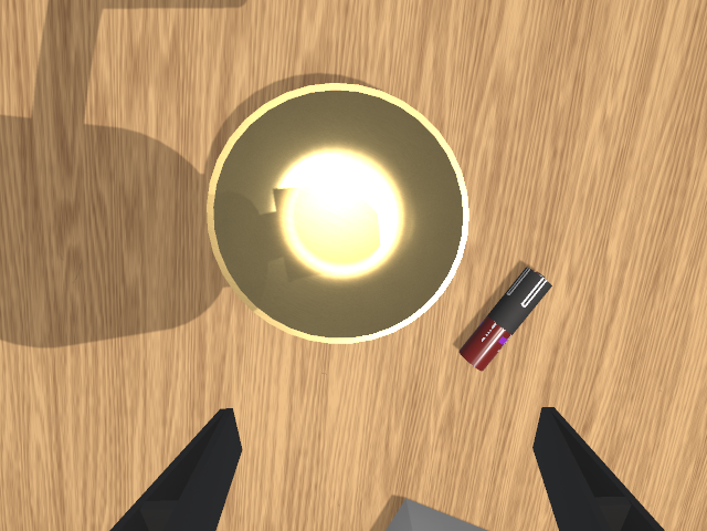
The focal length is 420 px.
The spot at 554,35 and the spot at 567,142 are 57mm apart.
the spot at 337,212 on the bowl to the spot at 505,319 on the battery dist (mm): 113
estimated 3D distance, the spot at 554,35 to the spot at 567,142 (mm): 57
